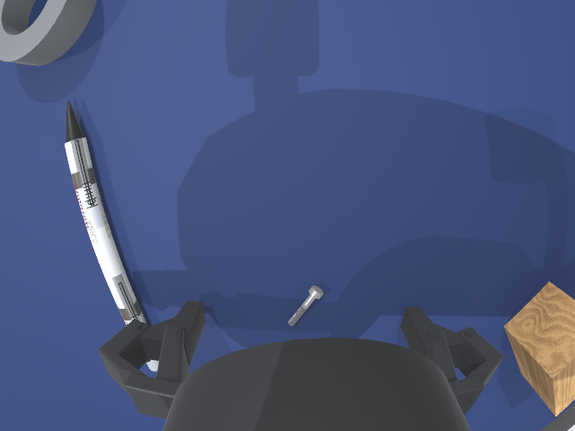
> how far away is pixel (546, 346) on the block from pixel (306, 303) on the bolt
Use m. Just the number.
0.135
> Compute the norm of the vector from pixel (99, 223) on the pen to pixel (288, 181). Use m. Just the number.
0.078
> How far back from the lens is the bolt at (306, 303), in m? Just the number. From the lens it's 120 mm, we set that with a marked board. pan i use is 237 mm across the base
0.12
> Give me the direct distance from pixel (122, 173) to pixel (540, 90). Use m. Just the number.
0.193
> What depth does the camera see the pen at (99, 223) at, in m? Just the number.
0.103
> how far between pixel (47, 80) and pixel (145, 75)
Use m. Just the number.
0.052
